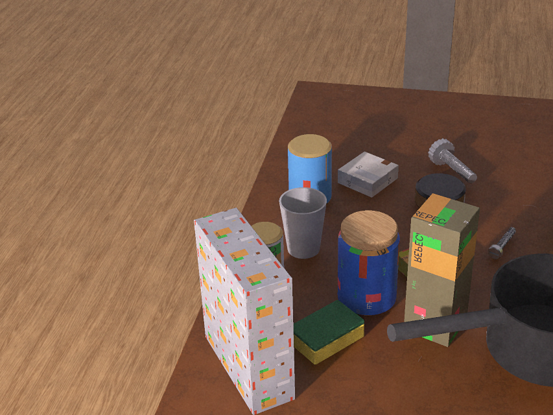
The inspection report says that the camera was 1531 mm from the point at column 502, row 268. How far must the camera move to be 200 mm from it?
1331 mm
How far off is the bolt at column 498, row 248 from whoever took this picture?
1717 mm
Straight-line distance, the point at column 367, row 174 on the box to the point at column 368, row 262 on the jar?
427 mm
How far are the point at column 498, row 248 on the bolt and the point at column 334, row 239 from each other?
317 mm
